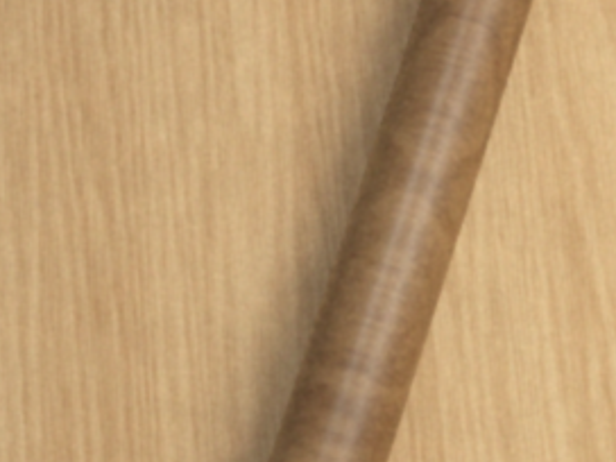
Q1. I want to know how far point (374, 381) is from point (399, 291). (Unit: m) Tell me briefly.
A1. Straight line: 0.02 m.

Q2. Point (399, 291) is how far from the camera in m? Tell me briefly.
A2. 0.57 m, roughly.

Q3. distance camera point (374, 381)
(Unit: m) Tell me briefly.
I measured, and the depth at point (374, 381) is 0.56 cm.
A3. That 0.56 cm doesn't fit this picture. I'd estimate 0.56 m.

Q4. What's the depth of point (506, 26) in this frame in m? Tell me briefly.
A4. About 0.59 m.

